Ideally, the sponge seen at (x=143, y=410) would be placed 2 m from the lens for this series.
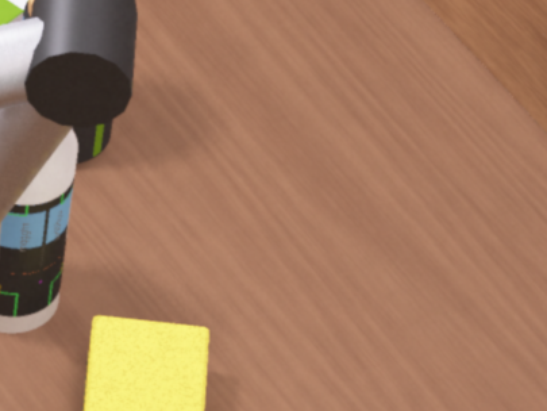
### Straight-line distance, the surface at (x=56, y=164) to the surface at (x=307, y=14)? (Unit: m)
Around 0.36 m.

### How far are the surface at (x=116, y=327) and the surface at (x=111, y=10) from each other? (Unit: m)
Estimated: 0.43 m.

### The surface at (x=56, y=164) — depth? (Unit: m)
Roughly 2.37 m.

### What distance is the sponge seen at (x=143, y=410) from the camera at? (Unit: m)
Approximately 2.38 m.

